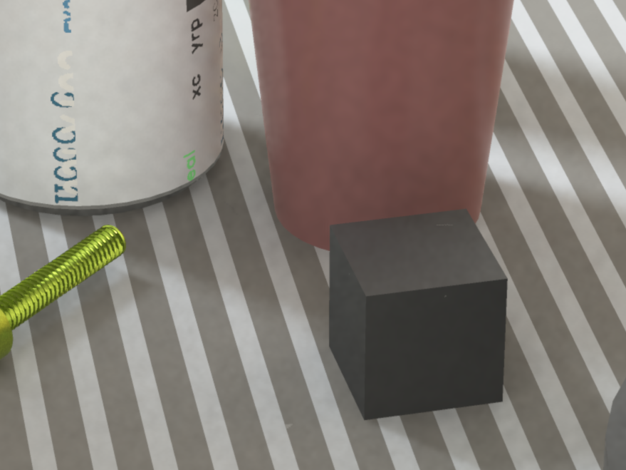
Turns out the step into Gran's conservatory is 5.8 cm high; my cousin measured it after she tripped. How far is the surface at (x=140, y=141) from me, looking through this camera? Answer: 70.9 cm
